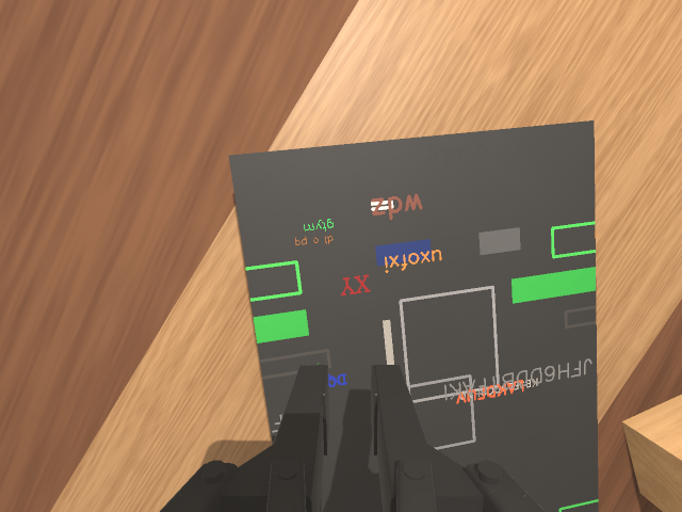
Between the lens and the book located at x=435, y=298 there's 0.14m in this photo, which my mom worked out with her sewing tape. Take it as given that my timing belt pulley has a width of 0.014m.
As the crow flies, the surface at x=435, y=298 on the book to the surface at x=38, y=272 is 0.149m.
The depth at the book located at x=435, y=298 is 0.14m.
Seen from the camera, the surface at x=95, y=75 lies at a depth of 0.134m.
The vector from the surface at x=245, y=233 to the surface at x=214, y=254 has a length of 0.027m.
